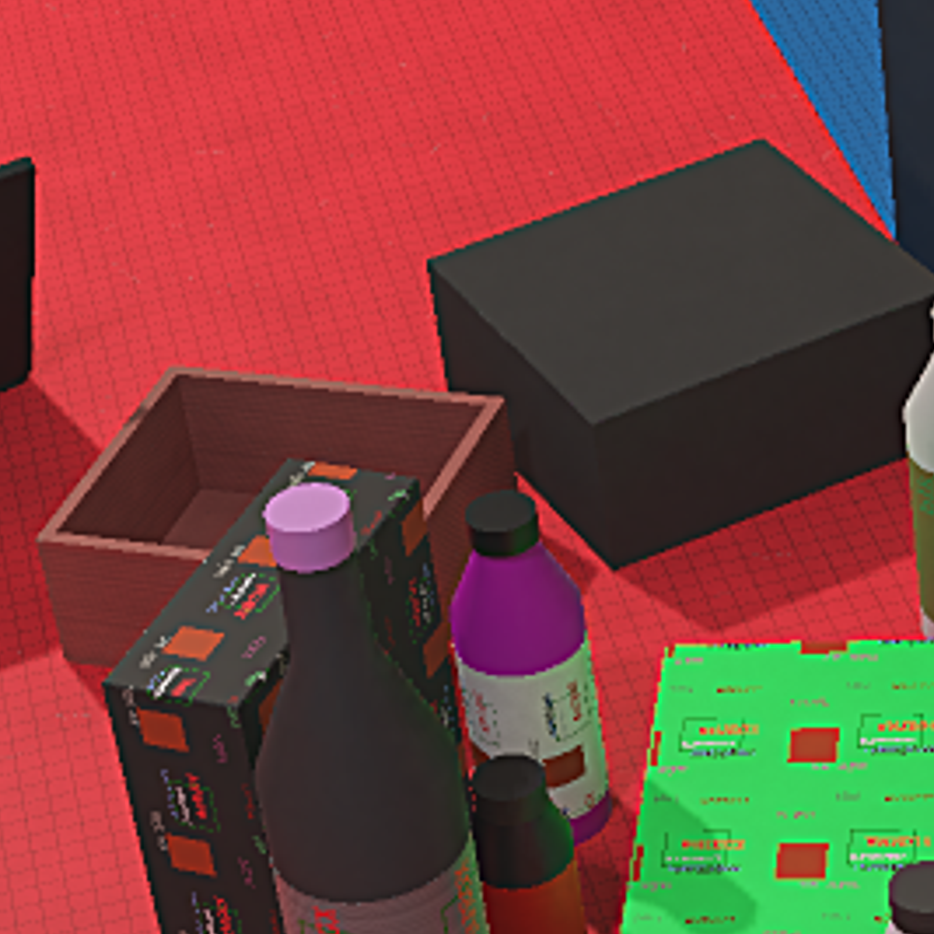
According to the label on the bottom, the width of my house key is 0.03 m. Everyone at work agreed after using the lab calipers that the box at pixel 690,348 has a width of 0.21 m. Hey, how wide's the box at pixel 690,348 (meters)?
0.21
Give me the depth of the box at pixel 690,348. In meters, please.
1.86
